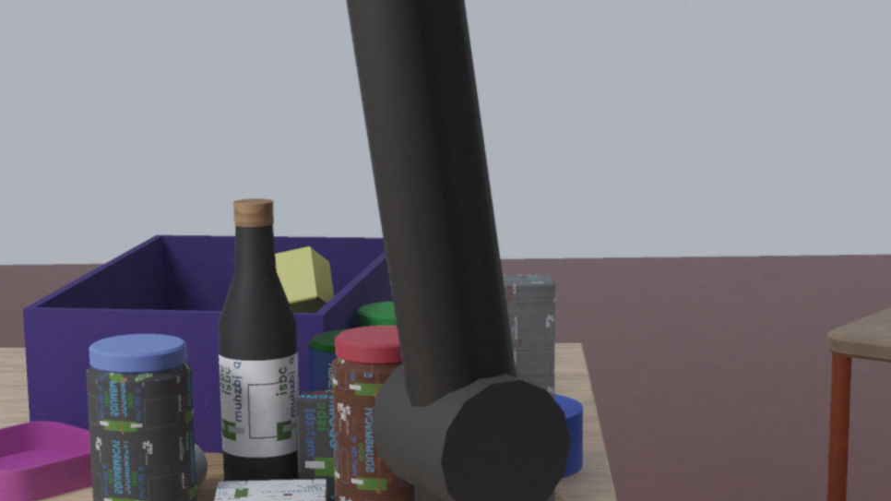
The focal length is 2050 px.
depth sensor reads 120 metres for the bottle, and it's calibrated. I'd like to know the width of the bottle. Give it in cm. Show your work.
120 metres can't be right, so I'll go by the picture.
Distance from the camera ≈ 154.4 cm
Endpoints: (219, 340), (296, 338)
Apparent span = √((296 - 219)² + (340 - 338)²) = 77 px
Actual span = distance from the camera × apparent span / focal length = 154.4 × 77 / 2050 = 5.8 cm
